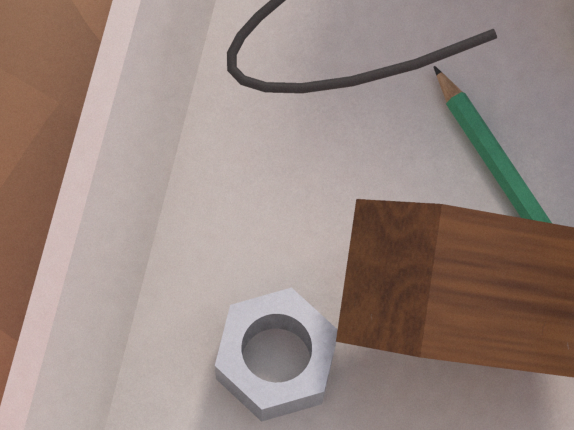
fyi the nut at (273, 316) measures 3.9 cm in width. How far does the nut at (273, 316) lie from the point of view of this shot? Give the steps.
Actual span ≈ 3.9 cm (your figure)
Opposite edges: (221, 341), (330, 367)
Span in the image = √((330 − 221)² + (367 − 341)²) = 112 px
Focal length ≈ 1900 px
Distance from the camera = focal length × actual span / span in the image = 1900 × 3.9 / 112 = 66.2 cm
